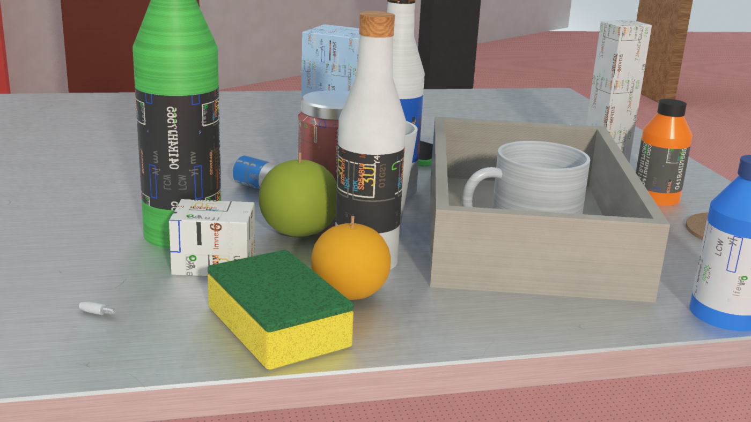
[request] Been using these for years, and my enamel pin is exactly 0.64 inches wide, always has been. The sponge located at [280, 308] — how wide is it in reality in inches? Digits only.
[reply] 4
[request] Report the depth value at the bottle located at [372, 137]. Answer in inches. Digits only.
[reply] 29.5
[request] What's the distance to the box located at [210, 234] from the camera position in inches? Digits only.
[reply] 30
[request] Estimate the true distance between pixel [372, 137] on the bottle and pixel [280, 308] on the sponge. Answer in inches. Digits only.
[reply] 7.2
